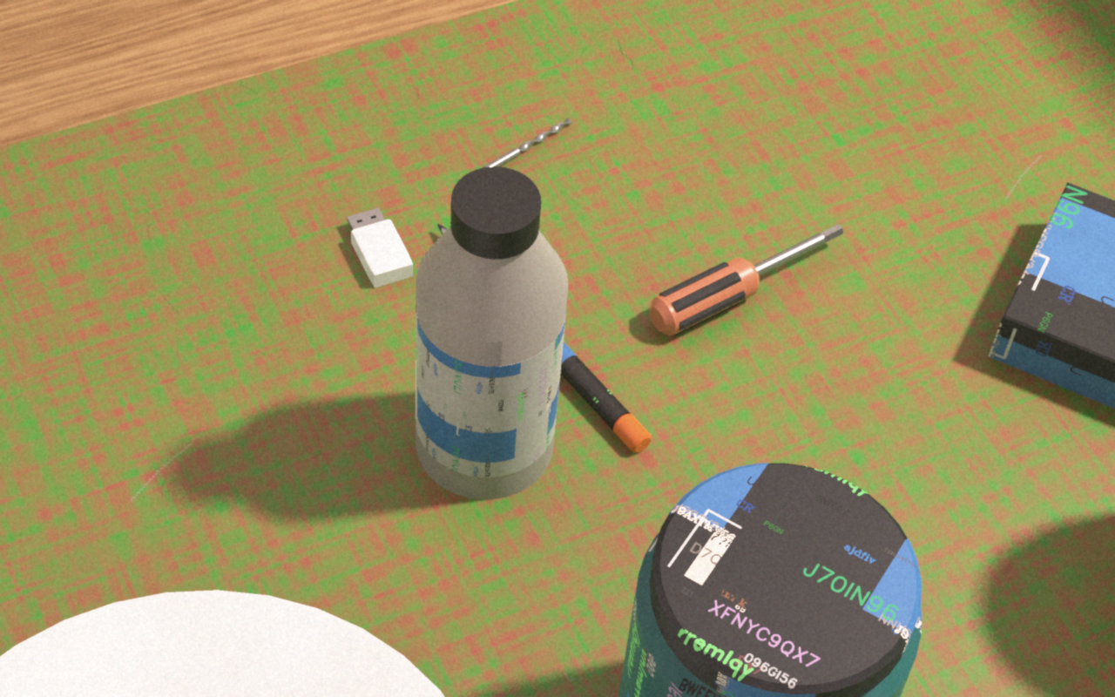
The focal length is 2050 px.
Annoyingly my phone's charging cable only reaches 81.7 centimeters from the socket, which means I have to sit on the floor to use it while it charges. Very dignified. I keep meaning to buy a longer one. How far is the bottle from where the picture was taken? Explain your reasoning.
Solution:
Real span ≈ 5.2 cm
Opposite edges: (415, 330), (563, 335)
Span in pixels = √((563 - 415)² + (335 - 330)²) = 148 px
Distance = focal length · real span / span in pixels = 2050 · 5.2 / 148 = 72.0 cm
